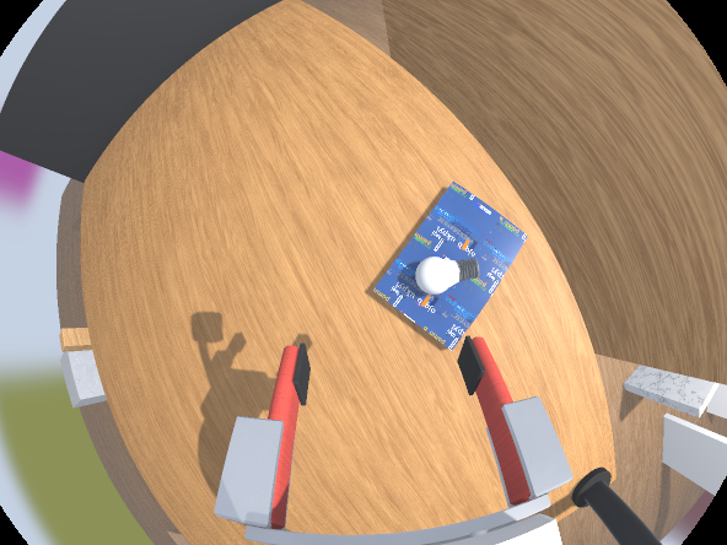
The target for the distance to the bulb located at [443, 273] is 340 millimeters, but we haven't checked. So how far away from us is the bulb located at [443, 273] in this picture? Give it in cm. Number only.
28.7
